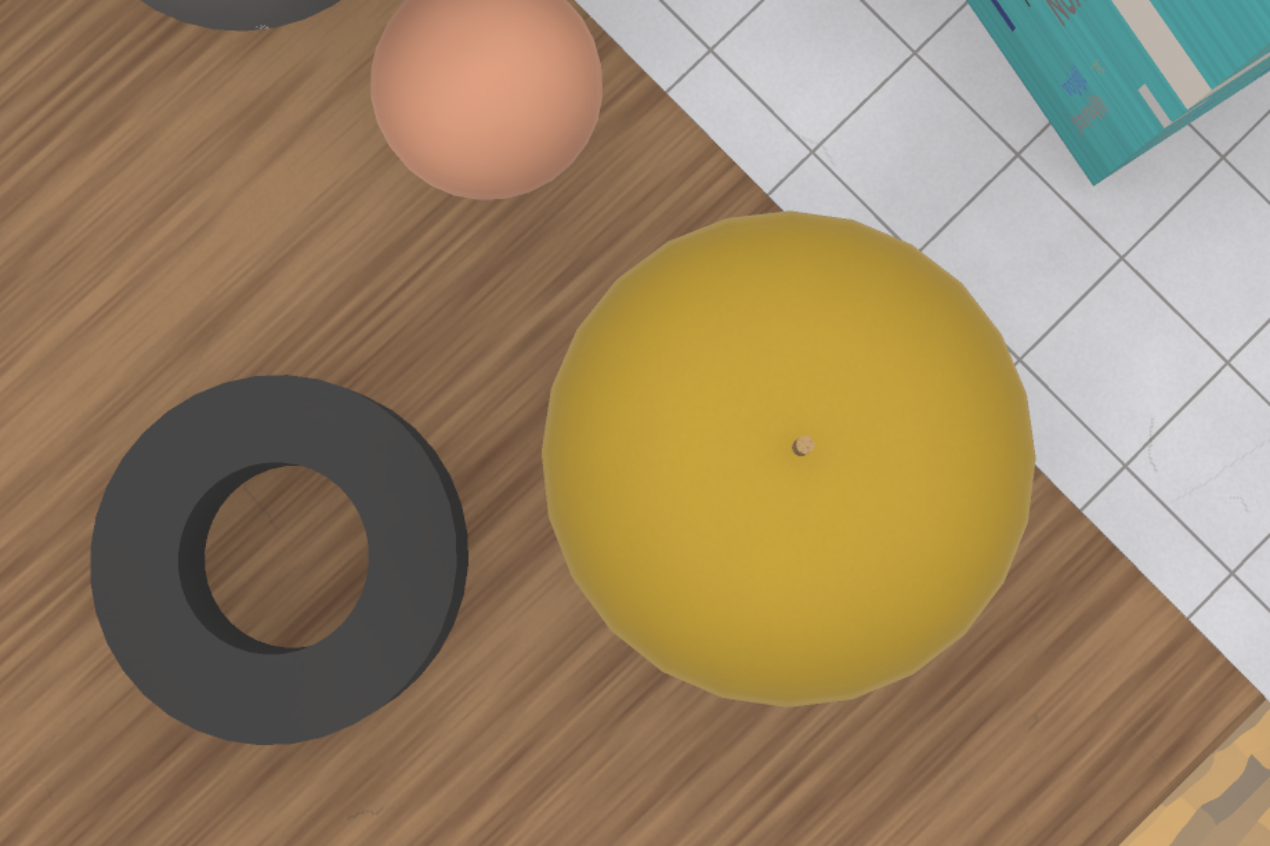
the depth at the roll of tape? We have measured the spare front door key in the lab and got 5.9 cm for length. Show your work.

True size ≈ 6.3 cm
Endpoints: (115, 657), (438, 458)
Size in the image = √((438 − 115)² + (657 − 458)²) = 379 px
Focal length ≈ 2000 px
Distance = focal length × true size ÷ size in the image = 2000 × 6.3 ÷ 379 = 33.2 cm
